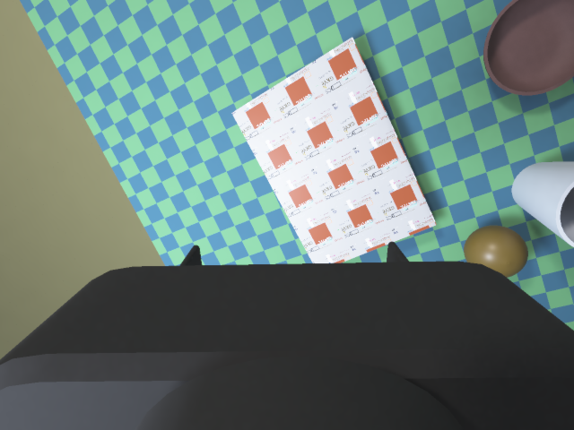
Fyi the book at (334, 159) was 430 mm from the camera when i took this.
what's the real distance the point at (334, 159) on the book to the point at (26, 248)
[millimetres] about 2426 mm
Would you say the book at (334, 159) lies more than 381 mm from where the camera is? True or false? true
